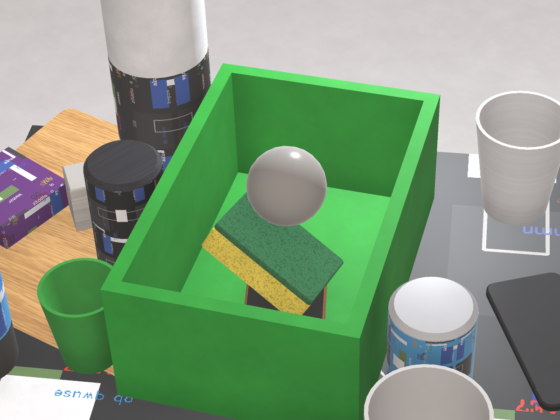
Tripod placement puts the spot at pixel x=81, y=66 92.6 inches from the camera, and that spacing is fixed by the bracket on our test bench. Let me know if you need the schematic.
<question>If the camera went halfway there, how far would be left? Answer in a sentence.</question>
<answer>Going by the figure you gave, it's 46.3 inches.</answer>
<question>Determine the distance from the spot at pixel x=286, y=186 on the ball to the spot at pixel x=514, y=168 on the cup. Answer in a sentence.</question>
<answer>It comes to 7 inches.</answer>
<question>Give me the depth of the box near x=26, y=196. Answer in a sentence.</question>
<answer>The camera is 40.4 inches from the box near x=26, y=196.</answer>
